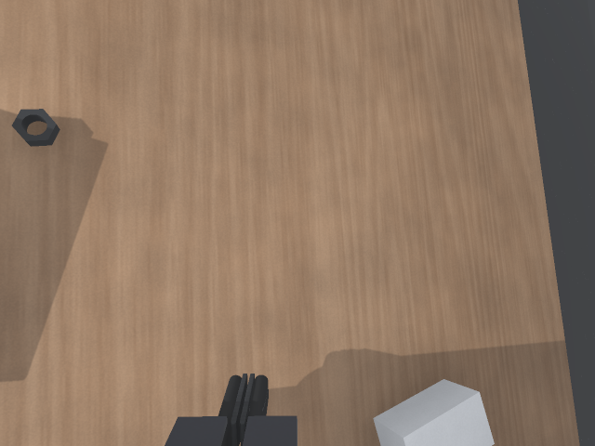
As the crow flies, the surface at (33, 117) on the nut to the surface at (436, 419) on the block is 22.1 centimetres.
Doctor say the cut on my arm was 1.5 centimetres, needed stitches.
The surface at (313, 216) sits 19 centimetres from the camera.
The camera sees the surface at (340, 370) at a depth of 18.4 centimetres.
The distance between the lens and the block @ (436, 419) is 17.3 centimetres.
